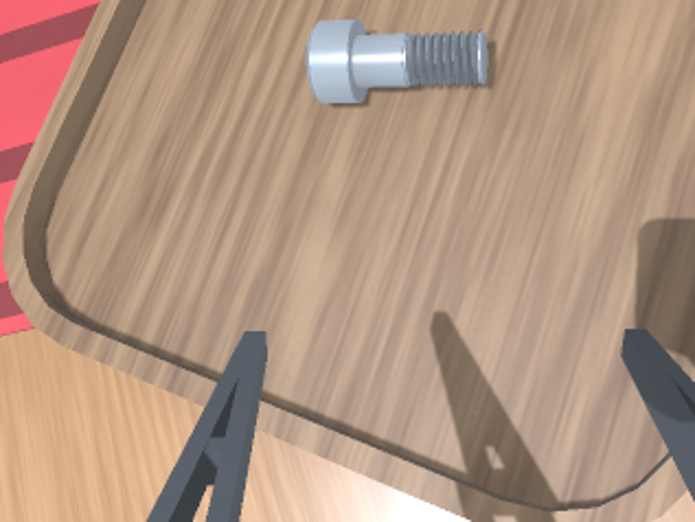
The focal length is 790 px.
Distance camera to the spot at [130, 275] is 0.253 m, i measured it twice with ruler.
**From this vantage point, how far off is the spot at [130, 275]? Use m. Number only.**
0.253

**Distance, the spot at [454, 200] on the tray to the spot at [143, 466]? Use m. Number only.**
0.121

